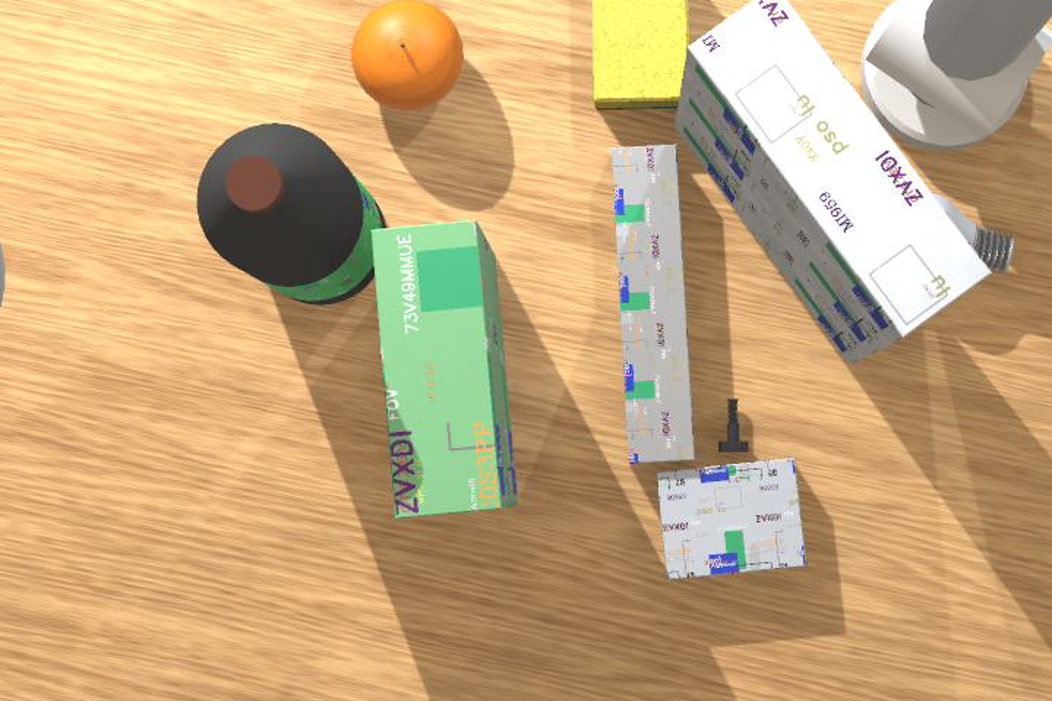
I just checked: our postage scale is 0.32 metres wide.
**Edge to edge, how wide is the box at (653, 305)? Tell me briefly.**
My estimate is 0.04 metres.

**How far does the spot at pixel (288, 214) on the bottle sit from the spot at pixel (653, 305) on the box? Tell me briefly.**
Looks like 0.32 metres.

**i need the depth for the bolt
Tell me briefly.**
It's roughly 1.61 metres from the lens.

